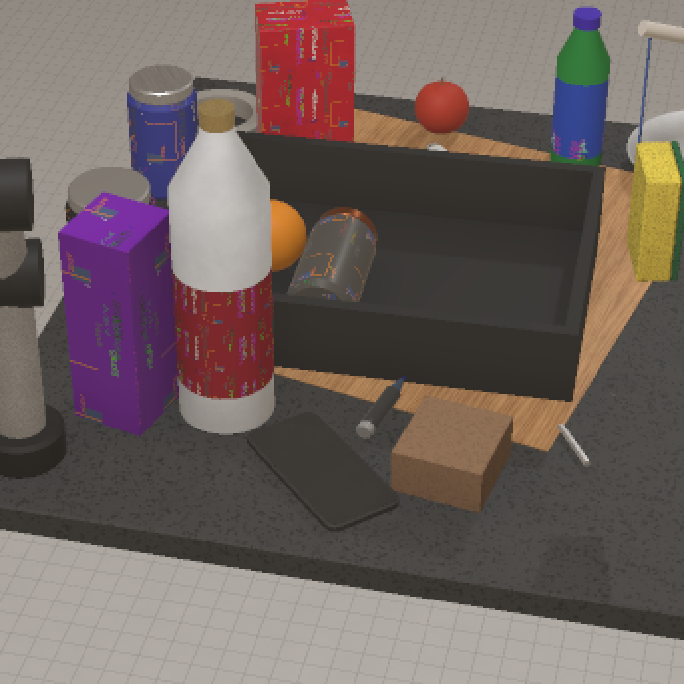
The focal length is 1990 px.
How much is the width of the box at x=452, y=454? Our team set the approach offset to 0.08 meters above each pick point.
0.09 meters or so.

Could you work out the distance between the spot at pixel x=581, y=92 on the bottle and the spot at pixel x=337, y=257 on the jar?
Looks like 0.38 meters.

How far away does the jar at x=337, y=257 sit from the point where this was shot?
Somewhere near 1.9 meters.

